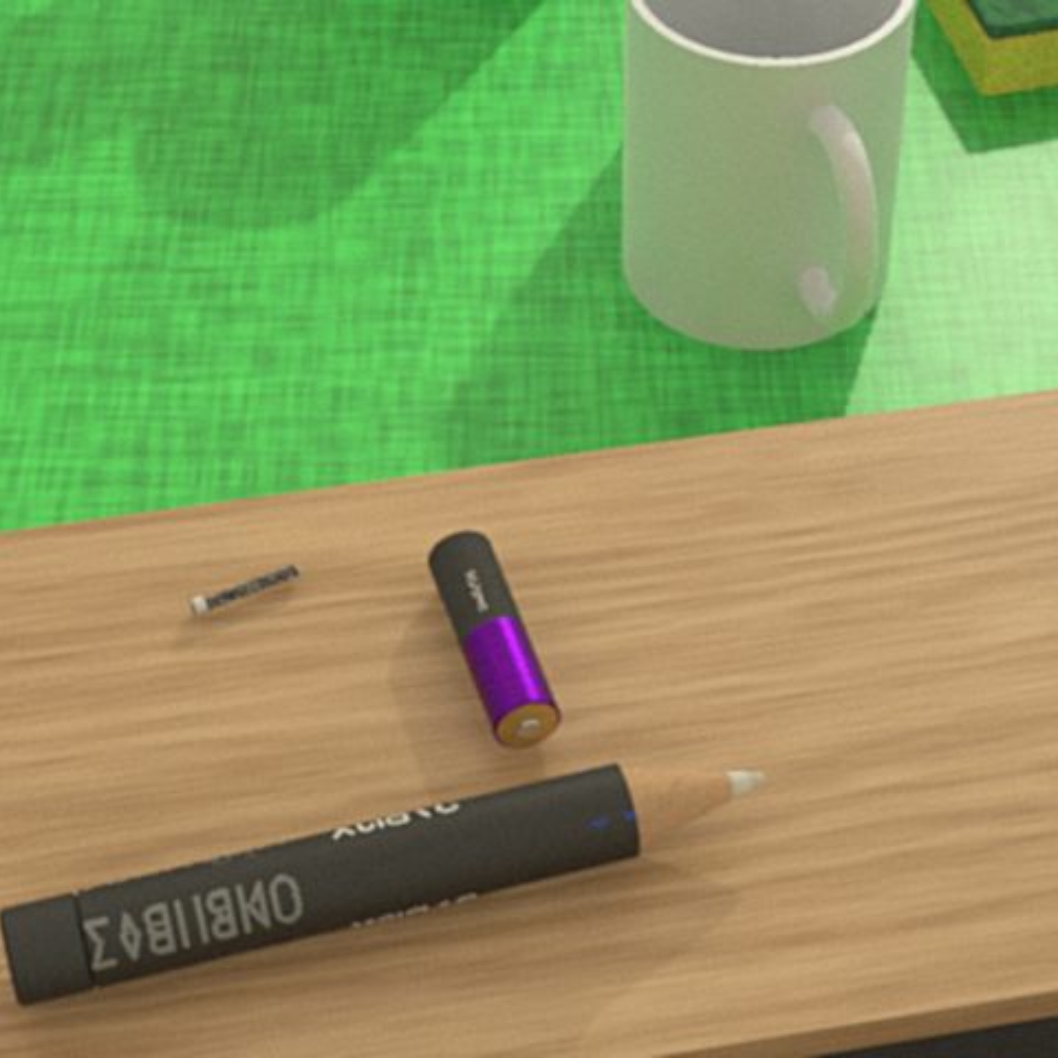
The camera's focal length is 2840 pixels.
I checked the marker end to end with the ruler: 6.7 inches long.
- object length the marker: 6.7 inches
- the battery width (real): 0.6 inches
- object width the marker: 0.8 inches
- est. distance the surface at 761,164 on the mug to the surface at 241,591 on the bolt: 13.5 inches
